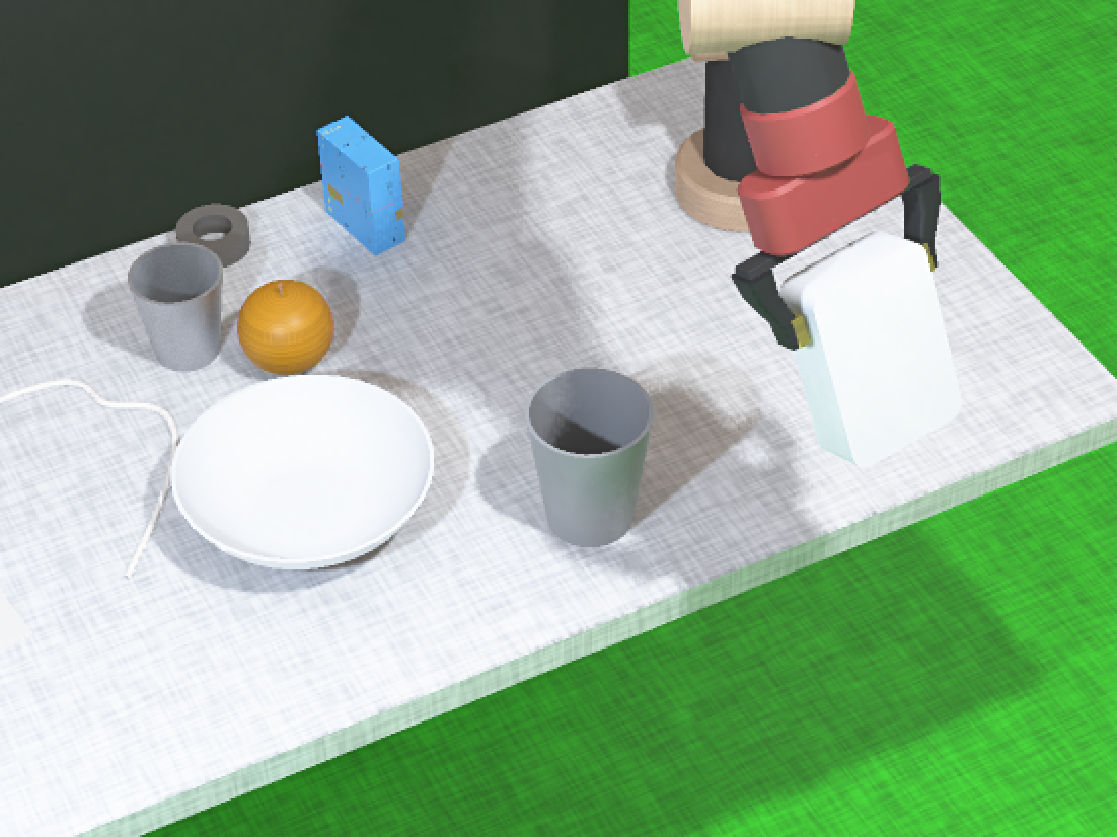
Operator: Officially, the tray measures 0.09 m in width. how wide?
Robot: The tray has a width of 0.09 m.
